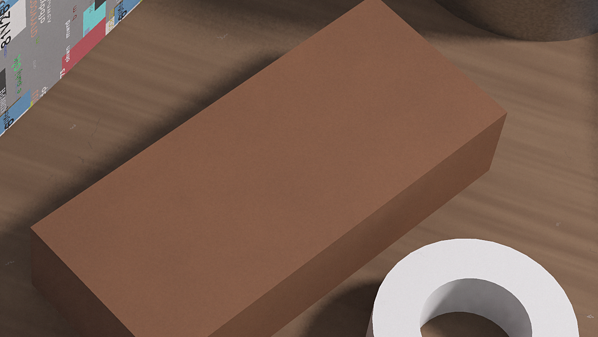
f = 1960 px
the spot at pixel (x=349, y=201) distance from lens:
55.6 cm
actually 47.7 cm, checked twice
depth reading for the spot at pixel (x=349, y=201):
47.7 cm
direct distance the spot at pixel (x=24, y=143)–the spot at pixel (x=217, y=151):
5.8 cm
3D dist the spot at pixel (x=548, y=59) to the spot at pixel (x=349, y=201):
9.4 cm
